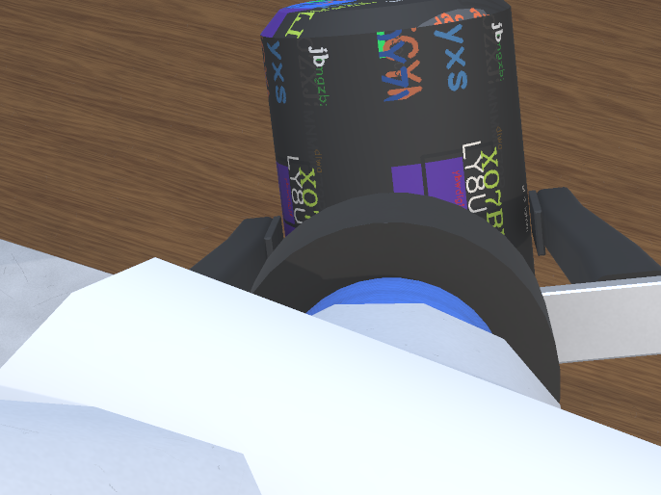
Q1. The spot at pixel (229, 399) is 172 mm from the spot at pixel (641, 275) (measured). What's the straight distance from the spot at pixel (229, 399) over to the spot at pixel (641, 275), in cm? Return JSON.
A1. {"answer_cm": 17.2}

